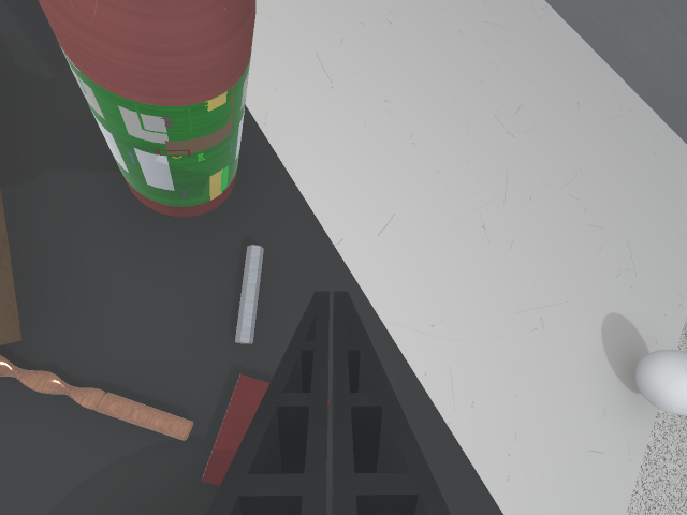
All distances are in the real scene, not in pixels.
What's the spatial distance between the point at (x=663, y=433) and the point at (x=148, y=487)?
1.619 meters.
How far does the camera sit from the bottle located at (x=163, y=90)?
0.11 meters.
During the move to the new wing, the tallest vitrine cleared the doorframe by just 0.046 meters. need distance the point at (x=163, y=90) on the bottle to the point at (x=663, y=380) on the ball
0.322 meters.
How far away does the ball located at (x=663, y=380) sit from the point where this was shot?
0.247 meters.
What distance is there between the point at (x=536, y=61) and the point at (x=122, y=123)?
0.346 meters.
